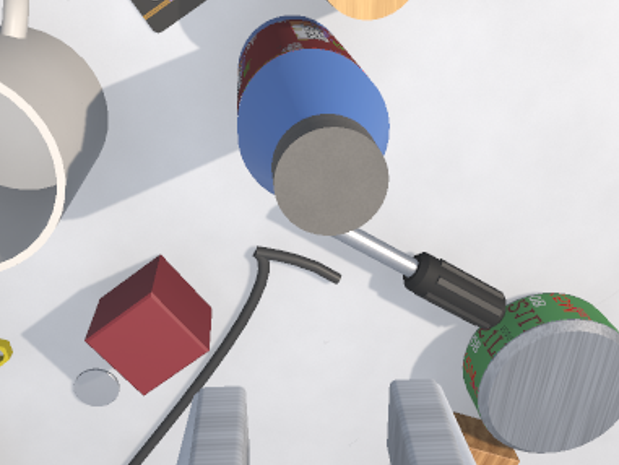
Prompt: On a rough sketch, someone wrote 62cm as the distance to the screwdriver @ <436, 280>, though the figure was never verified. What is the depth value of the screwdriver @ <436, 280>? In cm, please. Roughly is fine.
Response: Approximately 34cm.

